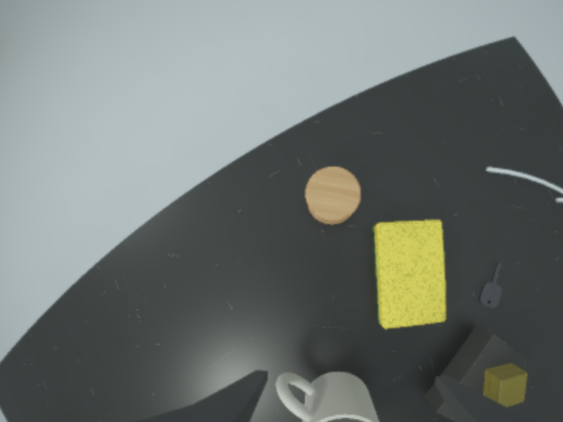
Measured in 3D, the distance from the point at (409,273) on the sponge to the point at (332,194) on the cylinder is 96 millimeters.
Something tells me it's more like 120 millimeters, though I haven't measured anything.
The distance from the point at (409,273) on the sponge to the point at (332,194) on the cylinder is 96 millimeters.
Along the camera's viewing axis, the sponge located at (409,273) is 247 millimeters out.
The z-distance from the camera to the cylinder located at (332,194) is 251 millimeters.
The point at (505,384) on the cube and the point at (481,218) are 167 millimeters apart.
